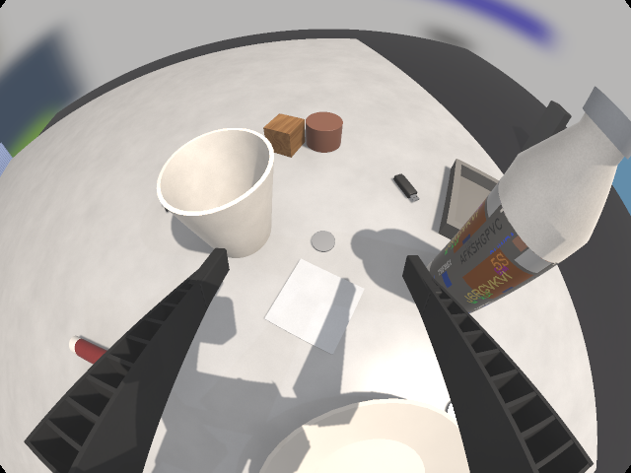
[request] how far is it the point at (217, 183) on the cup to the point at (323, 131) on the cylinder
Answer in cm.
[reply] 12cm
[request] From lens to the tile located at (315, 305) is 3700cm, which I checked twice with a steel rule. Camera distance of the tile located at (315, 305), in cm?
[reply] It looks closer to 18cm, so I'd double-check that 3700cm.
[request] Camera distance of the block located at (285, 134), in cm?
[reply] 24cm
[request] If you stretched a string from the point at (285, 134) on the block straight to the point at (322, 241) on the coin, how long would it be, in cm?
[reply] 12cm
